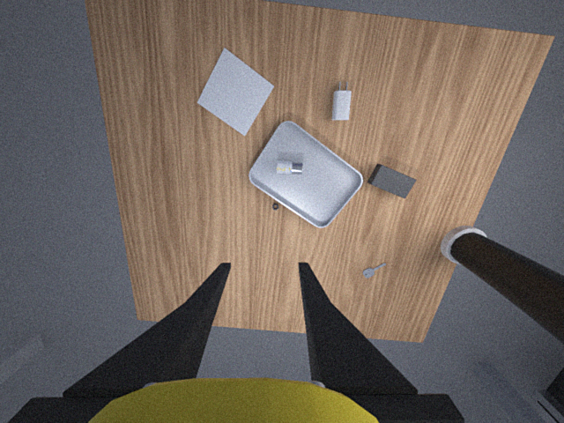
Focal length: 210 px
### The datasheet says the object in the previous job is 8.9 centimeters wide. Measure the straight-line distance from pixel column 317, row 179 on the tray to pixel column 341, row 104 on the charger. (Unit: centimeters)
14.3

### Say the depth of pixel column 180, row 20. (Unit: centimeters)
35.5

